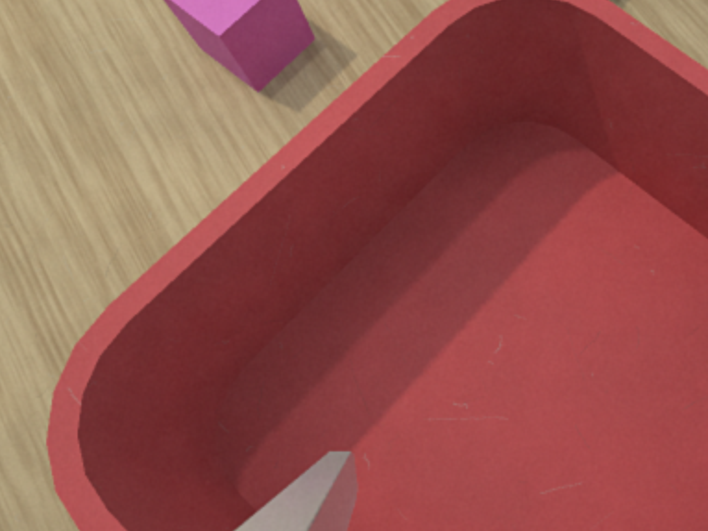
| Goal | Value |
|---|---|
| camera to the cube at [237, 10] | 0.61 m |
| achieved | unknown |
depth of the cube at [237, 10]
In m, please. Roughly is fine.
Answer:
0.25 m
